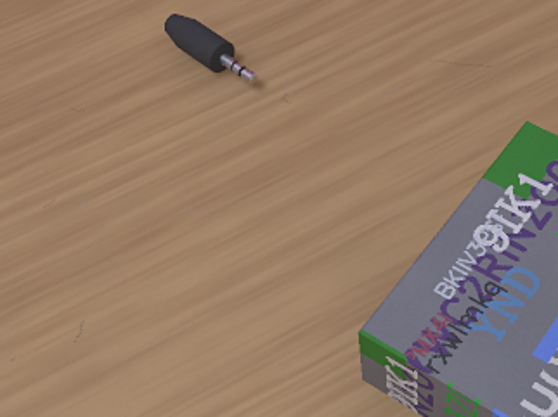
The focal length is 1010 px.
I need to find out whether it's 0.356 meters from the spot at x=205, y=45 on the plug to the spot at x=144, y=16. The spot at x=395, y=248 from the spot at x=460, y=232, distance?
roughly 0.034 meters
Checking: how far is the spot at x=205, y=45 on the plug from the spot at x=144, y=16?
roughly 0.035 meters
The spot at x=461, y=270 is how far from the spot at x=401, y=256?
roughly 0.038 meters
